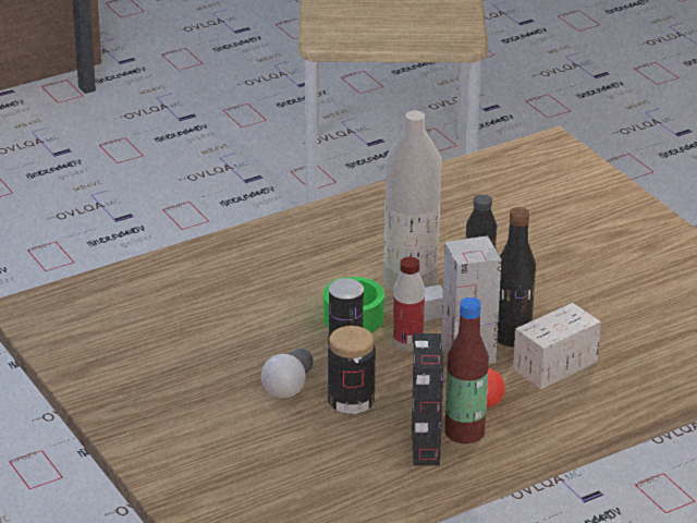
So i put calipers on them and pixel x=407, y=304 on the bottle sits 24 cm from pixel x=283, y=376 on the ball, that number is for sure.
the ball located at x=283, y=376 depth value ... 336 cm
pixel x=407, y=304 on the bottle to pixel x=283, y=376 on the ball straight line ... 24 cm
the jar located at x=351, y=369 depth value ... 331 cm
